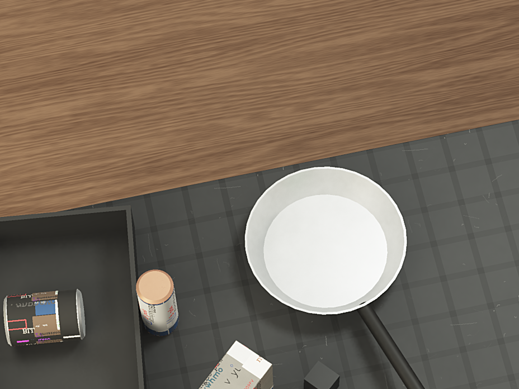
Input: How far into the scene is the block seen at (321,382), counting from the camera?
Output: ~2.69 m
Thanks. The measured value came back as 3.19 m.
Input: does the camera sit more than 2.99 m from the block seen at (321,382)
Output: yes
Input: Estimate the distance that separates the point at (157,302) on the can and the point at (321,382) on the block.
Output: ~0.31 m
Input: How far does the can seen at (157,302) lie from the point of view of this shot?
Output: ~3.13 m
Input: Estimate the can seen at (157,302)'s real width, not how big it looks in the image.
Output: ~0.06 m
